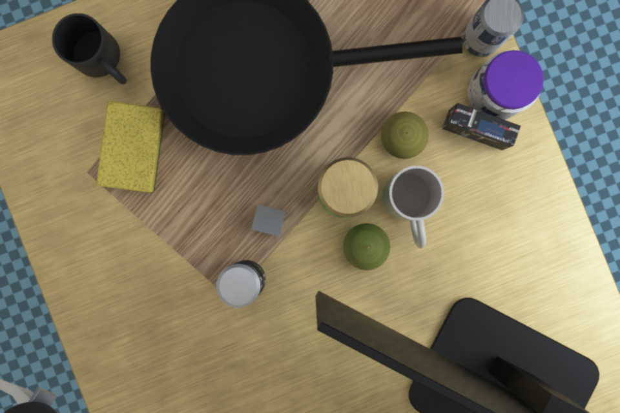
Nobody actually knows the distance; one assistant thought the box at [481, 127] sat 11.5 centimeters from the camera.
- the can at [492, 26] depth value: 105.3 centimeters
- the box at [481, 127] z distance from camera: 111.6 centimeters
